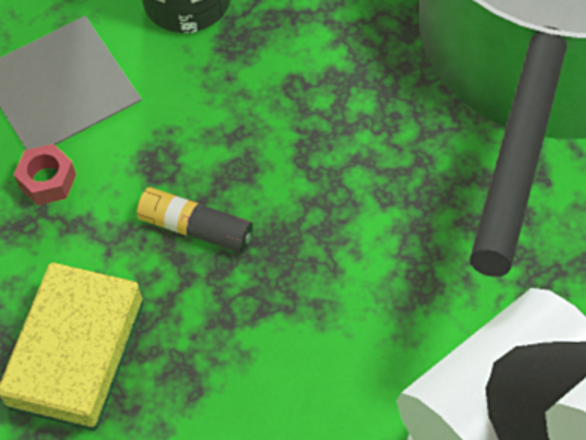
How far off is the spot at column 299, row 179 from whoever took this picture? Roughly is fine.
~92 centimeters
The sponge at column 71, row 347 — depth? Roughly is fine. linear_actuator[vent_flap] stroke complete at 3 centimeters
~84 centimeters
